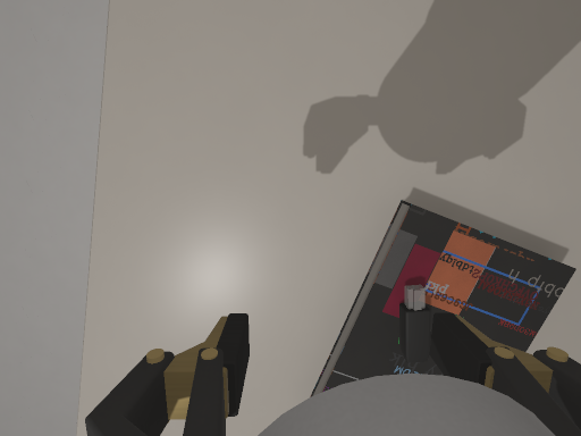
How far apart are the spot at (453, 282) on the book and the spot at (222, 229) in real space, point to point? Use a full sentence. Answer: The spot at (453, 282) on the book and the spot at (222, 229) are 17.5 centimetres apart.
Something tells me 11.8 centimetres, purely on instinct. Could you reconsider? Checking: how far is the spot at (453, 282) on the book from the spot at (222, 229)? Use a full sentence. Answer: The Euclidean distance from the spot at (453, 282) on the book to the spot at (222, 229) measures 17.5 centimetres.
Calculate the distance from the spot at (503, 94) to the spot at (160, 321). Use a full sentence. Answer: The 3D distance between the spot at (503, 94) and the spot at (160, 321) comes to 31.1 centimetres.
